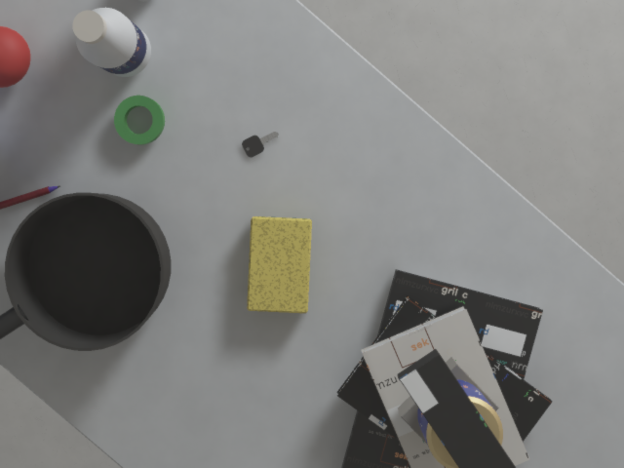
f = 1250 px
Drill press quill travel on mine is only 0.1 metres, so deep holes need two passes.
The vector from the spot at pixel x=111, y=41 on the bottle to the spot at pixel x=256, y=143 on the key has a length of 0.24 metres.
